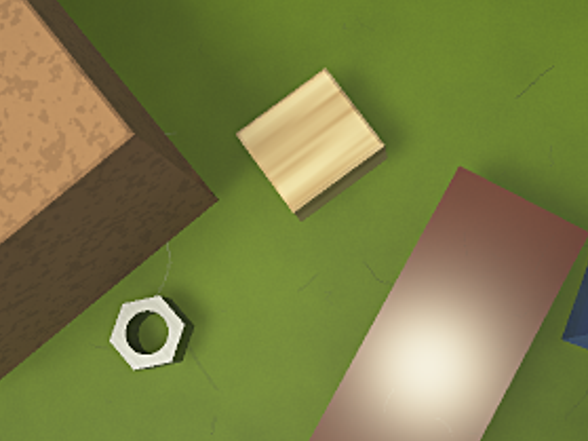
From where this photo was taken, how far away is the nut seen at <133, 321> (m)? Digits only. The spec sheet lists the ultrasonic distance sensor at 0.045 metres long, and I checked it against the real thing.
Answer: 0.234
